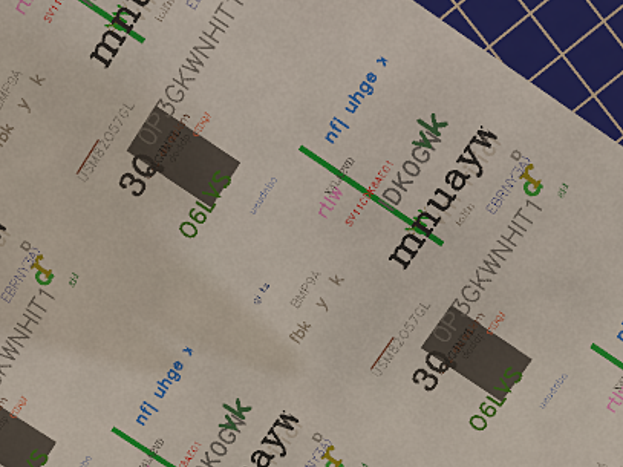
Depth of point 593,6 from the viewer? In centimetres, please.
13.7cm

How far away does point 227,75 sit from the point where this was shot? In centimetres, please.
14.9cm

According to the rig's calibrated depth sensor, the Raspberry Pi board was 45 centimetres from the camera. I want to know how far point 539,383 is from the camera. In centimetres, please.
15.1cm

